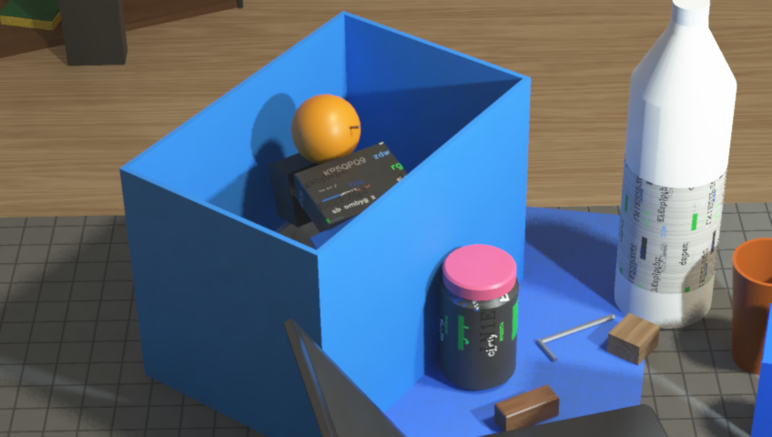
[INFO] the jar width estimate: 7 centimeters
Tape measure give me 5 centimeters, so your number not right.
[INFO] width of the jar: 5 centimeters
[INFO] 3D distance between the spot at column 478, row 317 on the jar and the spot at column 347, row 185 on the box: 12 centimeters
